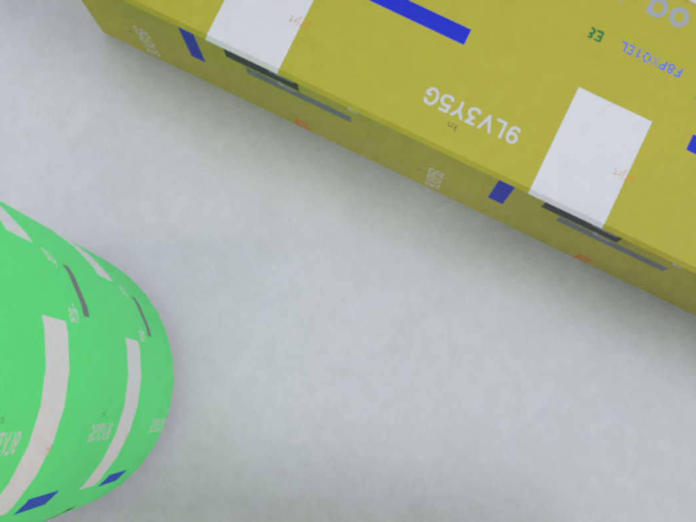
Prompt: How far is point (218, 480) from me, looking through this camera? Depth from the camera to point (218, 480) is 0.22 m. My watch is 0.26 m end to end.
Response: 0.22 m.

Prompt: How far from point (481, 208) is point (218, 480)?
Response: 0.066 m.

